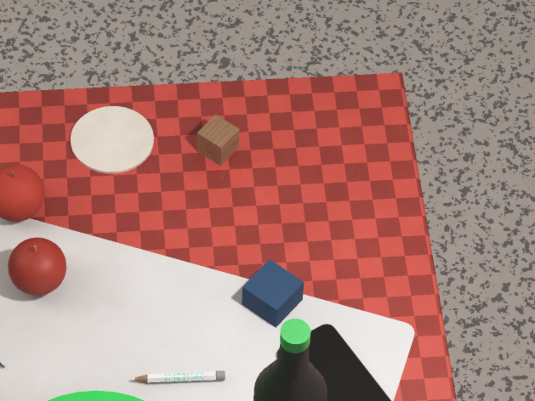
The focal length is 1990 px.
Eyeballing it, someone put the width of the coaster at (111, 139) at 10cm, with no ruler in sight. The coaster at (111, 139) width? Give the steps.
Depth ≈ 247.5 cm
Edge pixels: (71, 139), (153, 139)
Span in the image = 153 − 71 = 82 px
Actual span = depth × span in the image / focal length = 247.5 × 82 / 1990 = 10.2 cm
